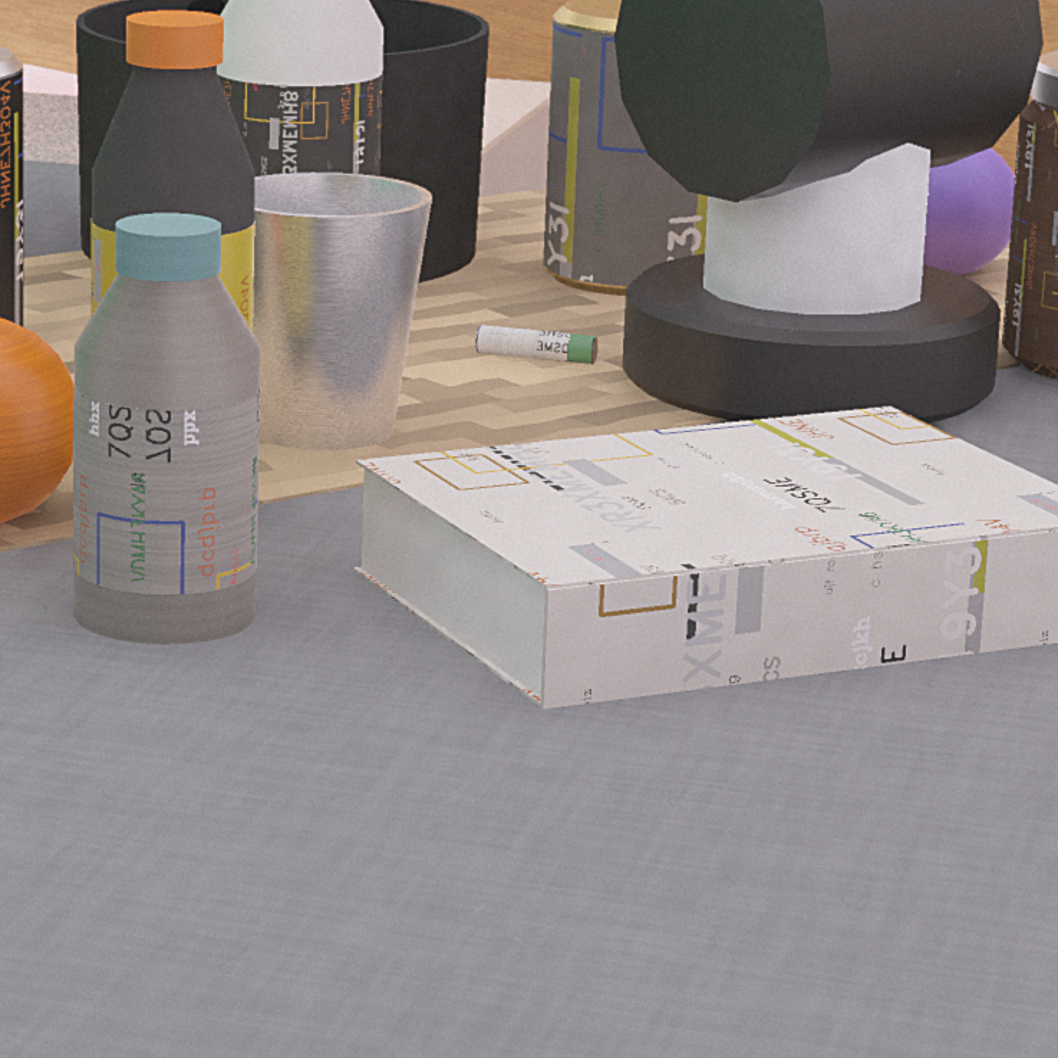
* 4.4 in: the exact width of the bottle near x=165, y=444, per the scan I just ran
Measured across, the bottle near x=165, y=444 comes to 4.4 in.
